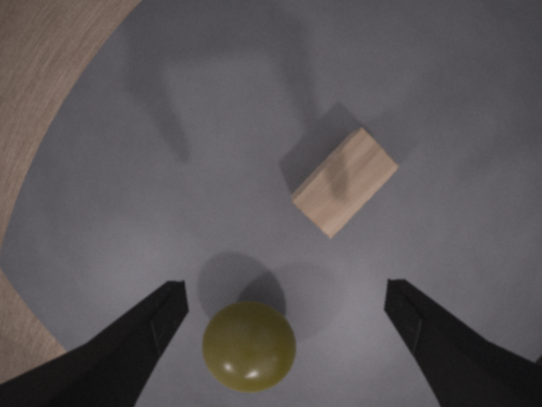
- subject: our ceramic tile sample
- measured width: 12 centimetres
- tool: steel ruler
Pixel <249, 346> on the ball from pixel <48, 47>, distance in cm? approx. 156.9 centimetres
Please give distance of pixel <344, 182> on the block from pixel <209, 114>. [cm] approx. 11.1 centimetres
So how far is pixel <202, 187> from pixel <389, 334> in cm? approx. 20.2 centimetres
